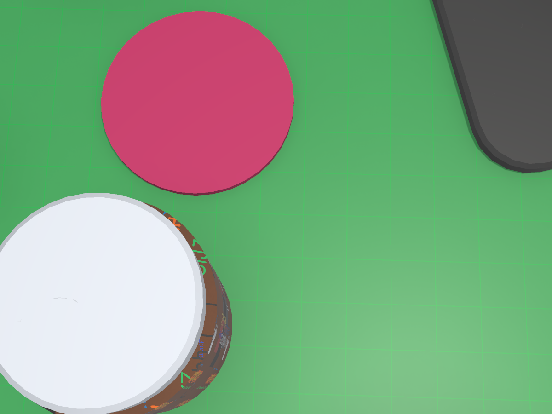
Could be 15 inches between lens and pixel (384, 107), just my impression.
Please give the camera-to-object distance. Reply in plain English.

I'd estimate 14.6 inches.

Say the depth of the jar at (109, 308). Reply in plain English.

Approximately 9.5 inches.

